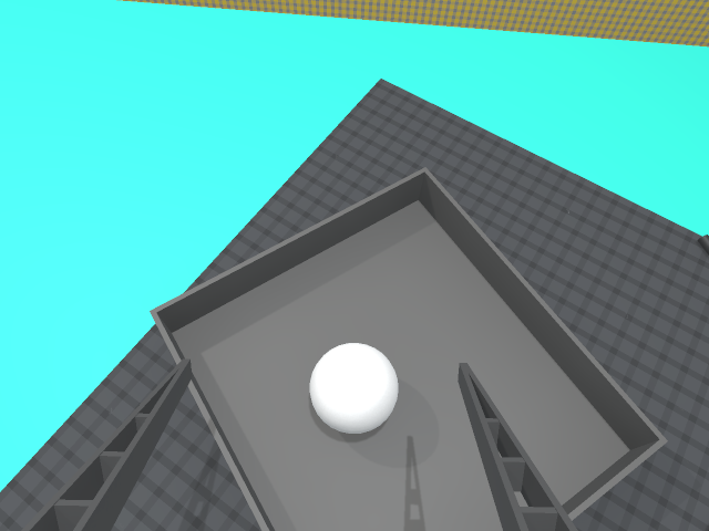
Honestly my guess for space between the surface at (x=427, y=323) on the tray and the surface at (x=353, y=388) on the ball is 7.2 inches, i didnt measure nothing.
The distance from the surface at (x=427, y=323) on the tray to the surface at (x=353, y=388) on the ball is 2.8 inches.
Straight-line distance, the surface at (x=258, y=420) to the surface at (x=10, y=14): 13.9 inches.
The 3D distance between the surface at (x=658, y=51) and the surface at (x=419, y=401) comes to 12.5 inches.
